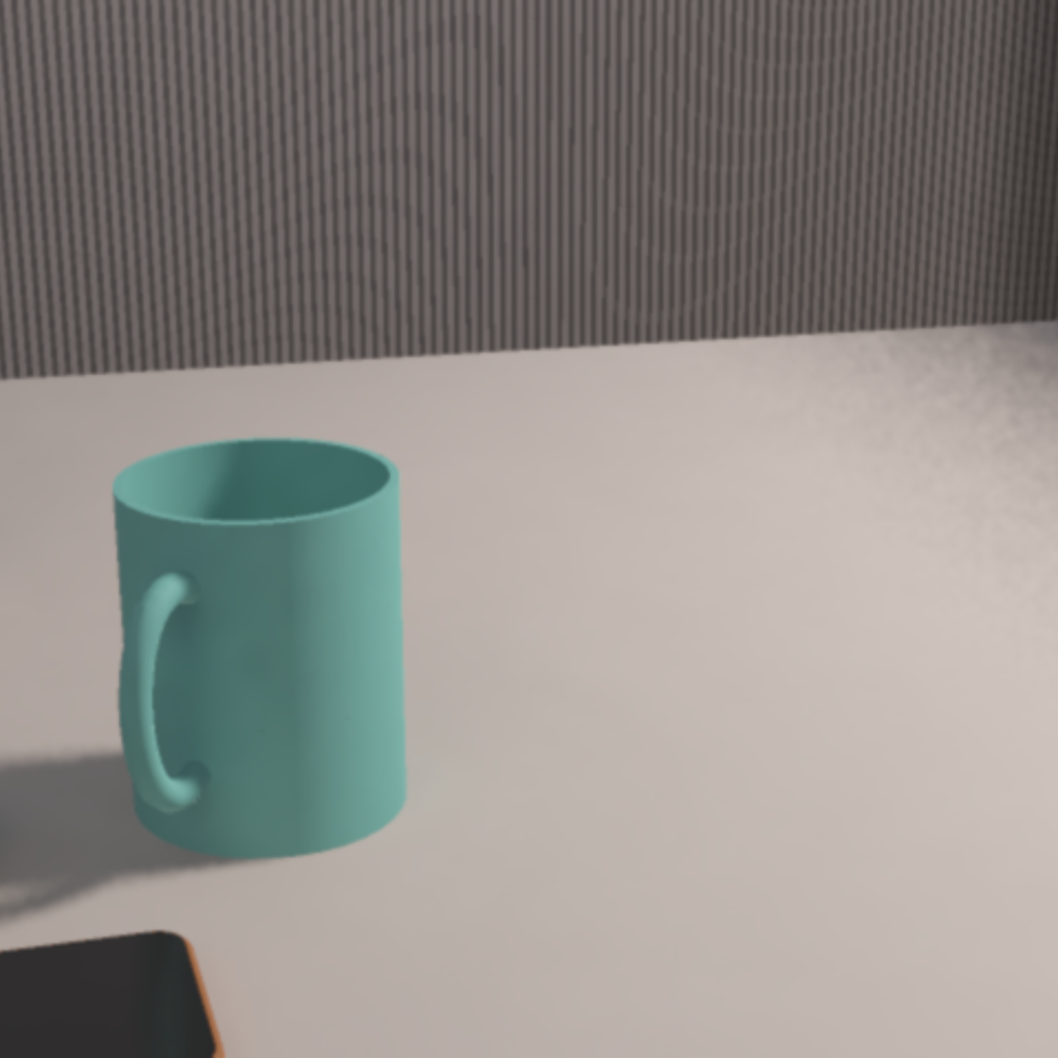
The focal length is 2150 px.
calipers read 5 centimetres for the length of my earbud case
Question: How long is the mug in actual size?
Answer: 14.1 centimetres or so.

